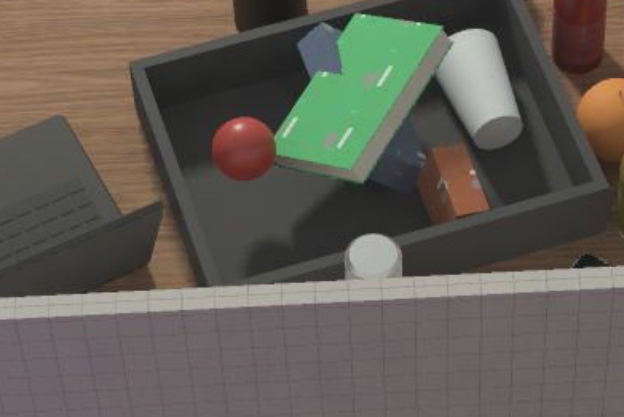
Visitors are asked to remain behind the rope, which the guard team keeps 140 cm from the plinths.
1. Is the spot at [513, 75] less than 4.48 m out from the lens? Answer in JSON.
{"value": true}
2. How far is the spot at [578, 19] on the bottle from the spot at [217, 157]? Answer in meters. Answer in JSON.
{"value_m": 0.39}
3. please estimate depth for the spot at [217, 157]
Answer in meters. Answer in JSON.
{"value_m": 2.79}
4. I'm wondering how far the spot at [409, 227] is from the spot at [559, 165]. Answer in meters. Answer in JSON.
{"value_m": 0.17}
